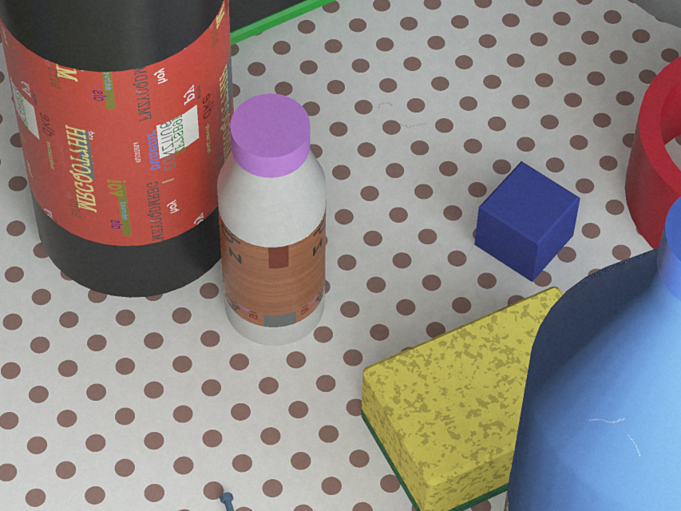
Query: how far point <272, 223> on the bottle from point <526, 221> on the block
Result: Point <272, 223> on the bottle and point <526, 221> on the block are 0.128 m apart.
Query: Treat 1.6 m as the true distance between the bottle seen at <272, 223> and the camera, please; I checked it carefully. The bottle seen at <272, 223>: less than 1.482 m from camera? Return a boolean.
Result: False
